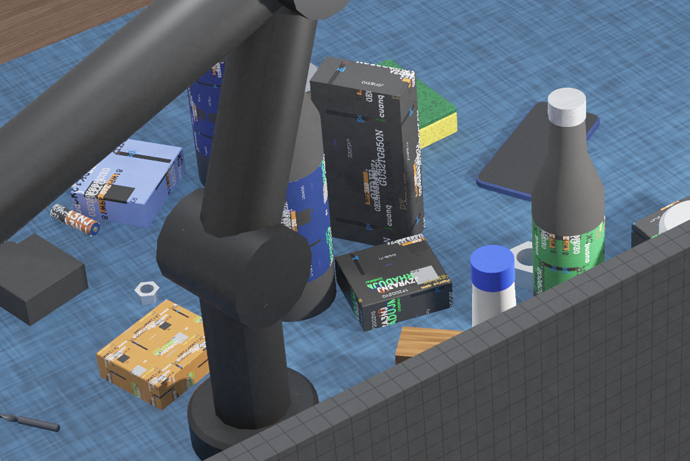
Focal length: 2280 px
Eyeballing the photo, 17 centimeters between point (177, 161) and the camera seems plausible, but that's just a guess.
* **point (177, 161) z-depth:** 213 centimeters
